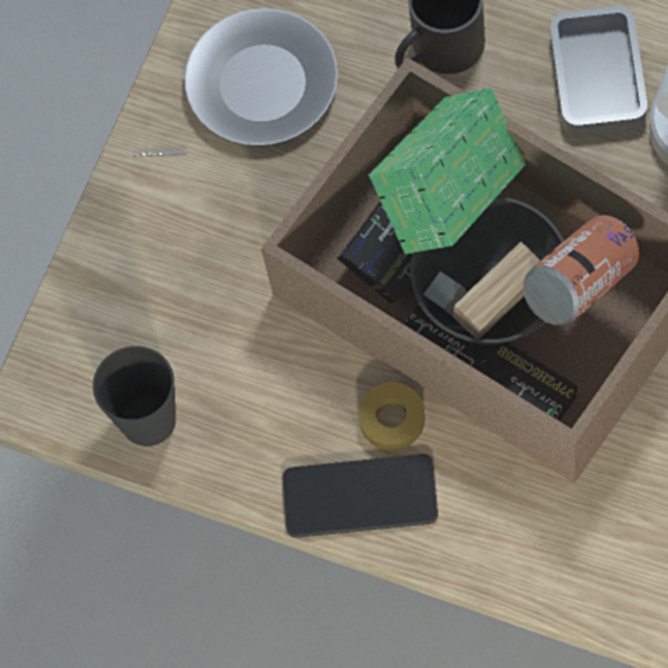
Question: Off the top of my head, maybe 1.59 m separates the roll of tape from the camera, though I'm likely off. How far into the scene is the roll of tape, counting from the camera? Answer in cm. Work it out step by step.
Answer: Real size ≈ 6.7 cm
Edge pixels: (358, 416), (423, 416)
Size in pixels = 423 − 358 = 65 px
Focal length ≈ 2730 px
Depth = focal length × real size / size in pixels = 2730 × 6.7 / 65 = 281.4 cm
